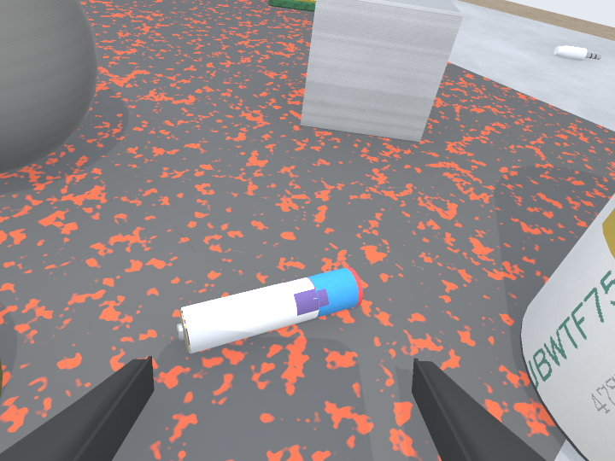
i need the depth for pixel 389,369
99mm
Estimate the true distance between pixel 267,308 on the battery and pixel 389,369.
33mm
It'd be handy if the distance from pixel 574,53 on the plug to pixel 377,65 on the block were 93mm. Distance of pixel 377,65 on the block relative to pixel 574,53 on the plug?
242mm
